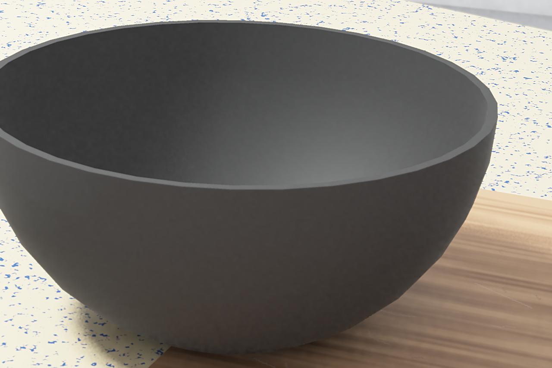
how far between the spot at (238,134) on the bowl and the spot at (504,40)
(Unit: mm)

254 mm

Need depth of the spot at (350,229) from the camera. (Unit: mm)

602 mm

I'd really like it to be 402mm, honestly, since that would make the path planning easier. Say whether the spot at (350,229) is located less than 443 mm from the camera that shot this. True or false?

False

